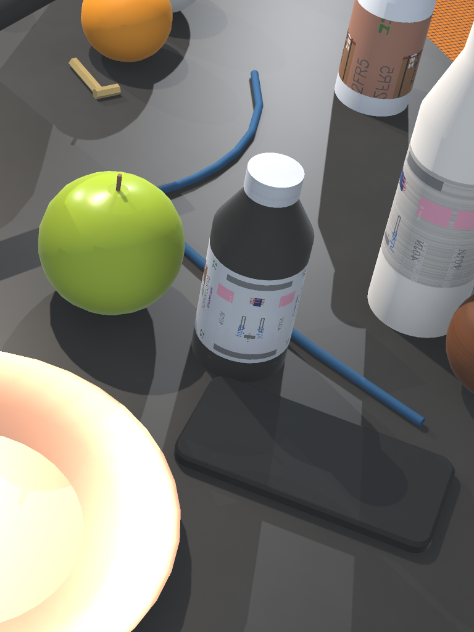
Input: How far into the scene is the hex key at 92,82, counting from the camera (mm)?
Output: approx. 989 millimetres
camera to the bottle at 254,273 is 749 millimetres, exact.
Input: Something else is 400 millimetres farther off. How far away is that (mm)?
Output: 1149 millimetres
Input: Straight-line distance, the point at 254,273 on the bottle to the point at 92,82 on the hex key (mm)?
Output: approx. 299 millimetres
